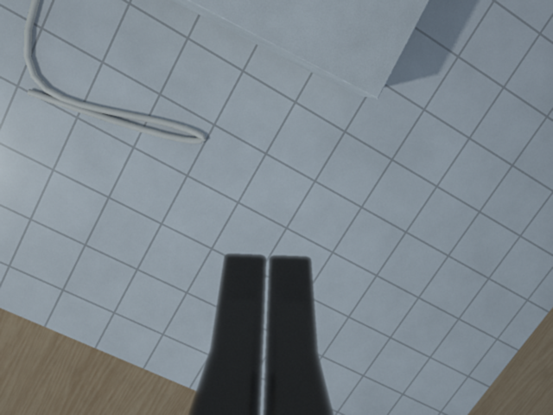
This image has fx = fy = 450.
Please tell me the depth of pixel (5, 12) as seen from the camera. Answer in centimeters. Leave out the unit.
37.5

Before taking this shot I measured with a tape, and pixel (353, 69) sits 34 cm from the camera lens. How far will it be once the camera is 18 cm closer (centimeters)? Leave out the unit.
16

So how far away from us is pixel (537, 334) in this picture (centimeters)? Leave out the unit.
149.6

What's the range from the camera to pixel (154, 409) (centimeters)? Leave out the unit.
147.6

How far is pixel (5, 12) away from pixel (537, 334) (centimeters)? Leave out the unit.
167

